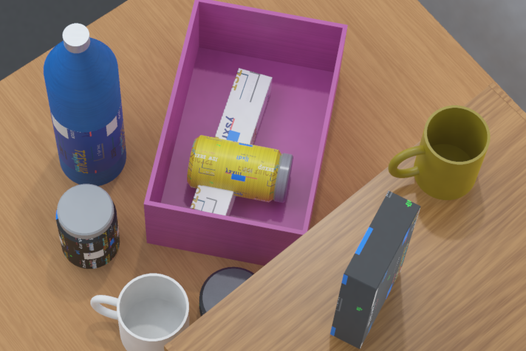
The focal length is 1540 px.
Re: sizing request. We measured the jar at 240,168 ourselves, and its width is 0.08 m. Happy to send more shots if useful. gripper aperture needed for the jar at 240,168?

0.08 m wide.

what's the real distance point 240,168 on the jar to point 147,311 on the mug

It comes to 0.25 m.

